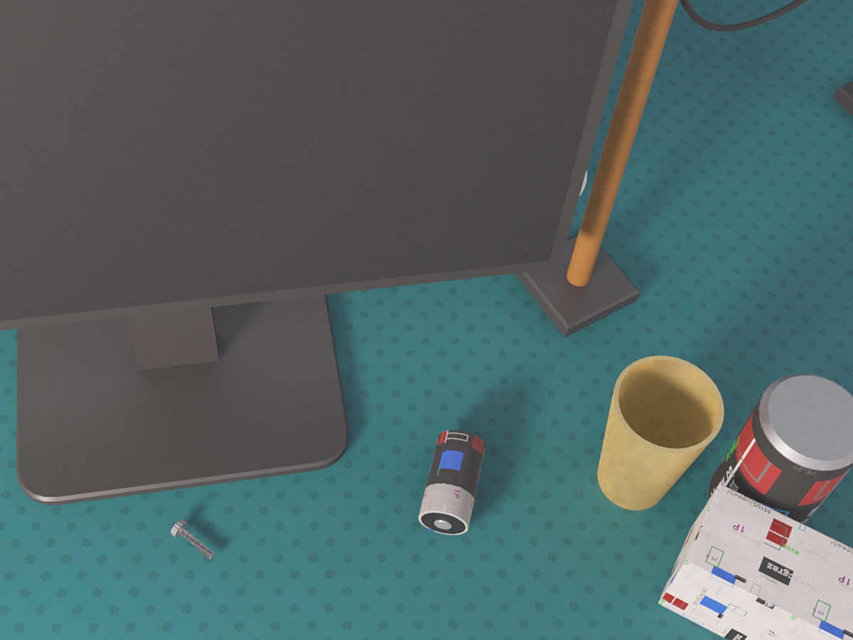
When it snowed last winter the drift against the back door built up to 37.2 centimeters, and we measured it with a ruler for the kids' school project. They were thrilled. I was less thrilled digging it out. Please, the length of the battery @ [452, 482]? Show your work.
Depth ≈ 76.9 cm
Edge pixels: (440, 533), (465, 432)
Span in the image = √((465 - 440)² + (533 - 432)²) = 104 px
Focal length ≈ 1170 px
Real span = depth × span in the image / focal length = 76.9 × 104 / 1170 = 6.8 cm
